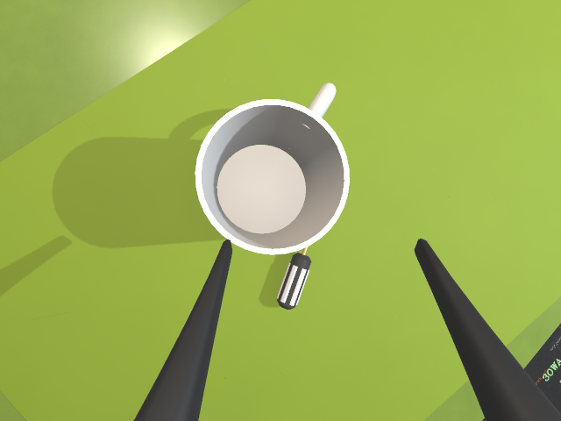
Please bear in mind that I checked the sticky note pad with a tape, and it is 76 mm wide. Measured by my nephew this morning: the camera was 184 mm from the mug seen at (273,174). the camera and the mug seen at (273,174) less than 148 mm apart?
No.

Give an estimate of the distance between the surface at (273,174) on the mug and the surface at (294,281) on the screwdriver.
I get 68 mm.

